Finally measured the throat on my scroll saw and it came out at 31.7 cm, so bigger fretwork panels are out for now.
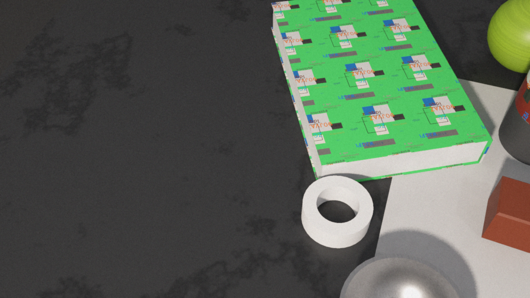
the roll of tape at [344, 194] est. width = 5.1 cm
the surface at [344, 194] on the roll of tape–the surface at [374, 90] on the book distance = 9.9 cm
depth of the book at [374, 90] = 45.3 cm
